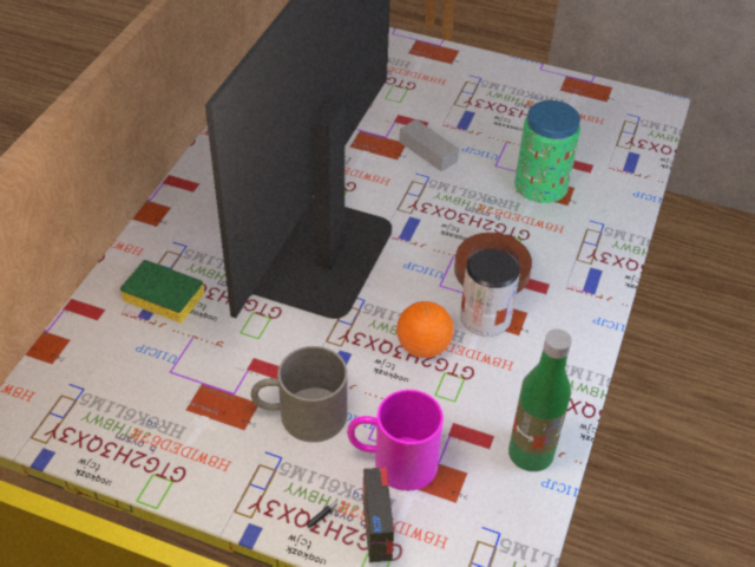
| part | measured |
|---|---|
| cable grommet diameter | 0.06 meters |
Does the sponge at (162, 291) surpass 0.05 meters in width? Yes
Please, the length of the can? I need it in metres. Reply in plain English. Around 0.12 meters long.
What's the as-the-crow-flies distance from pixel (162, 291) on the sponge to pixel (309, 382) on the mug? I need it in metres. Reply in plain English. approx 0.26 meters
